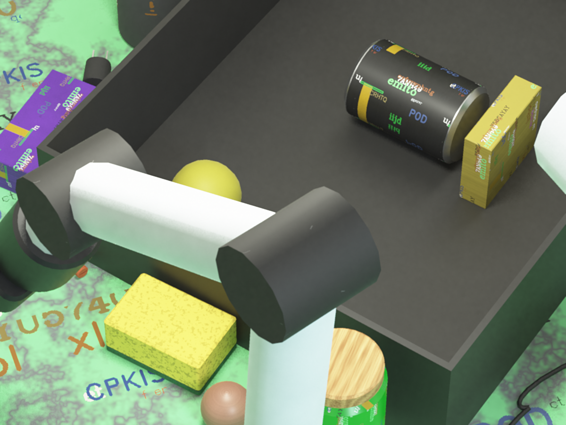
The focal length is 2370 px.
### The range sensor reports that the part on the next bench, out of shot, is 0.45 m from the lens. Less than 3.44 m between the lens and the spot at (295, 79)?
yes

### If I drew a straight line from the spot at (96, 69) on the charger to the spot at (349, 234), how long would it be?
0.84 m

